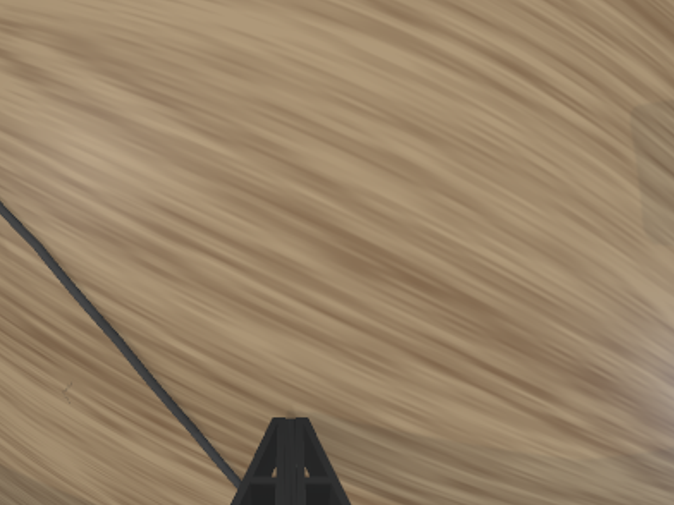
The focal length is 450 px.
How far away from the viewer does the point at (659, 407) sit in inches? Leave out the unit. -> 5
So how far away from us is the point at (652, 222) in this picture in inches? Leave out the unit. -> 4.5
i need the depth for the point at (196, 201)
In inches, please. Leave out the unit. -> 4.8
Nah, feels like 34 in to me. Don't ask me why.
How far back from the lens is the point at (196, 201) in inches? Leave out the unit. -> 4.8
